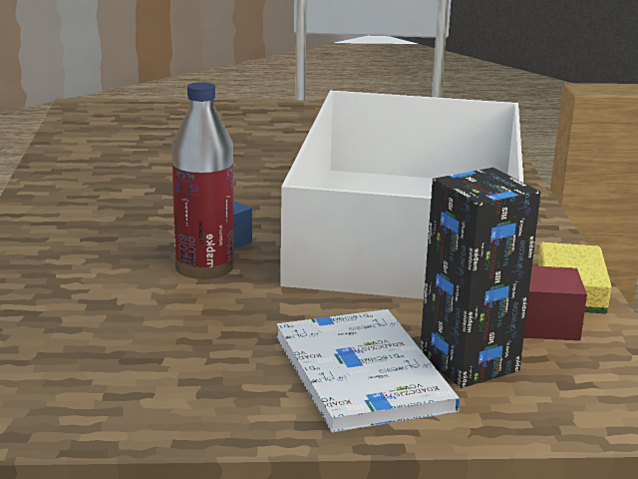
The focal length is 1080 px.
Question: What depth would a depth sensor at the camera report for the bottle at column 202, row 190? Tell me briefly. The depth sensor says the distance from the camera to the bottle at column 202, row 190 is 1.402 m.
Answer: Based on your figure, 1.402 m.

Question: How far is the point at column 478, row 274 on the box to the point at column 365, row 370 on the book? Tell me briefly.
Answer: Straight line: 0.169 m.

